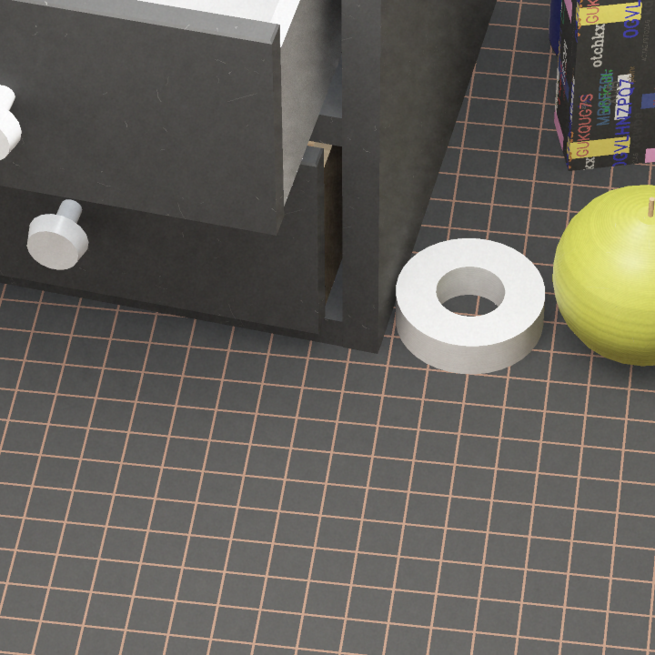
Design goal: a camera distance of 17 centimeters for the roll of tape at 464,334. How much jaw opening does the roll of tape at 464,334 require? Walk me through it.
Distance ≈ 148.1 cm
Edges: (396, 306), (544, 306)
Apparent size = 544 - 396 = 148 px
Focal length ≈ 3220 px
True size = distance × apparent size / focal length = 148.1 × 148 / 3220 = 6.8 cm
